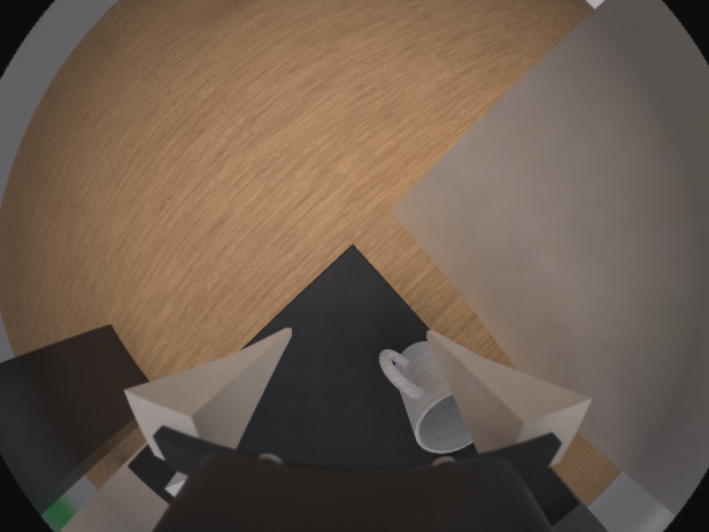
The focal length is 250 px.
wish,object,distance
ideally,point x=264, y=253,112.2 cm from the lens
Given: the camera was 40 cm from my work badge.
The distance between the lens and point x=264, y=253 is 89.3 cm.
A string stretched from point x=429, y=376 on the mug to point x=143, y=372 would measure 147.6 cm.
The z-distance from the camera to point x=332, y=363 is 26.4 cm.
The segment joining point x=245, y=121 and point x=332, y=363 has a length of 102 cm.
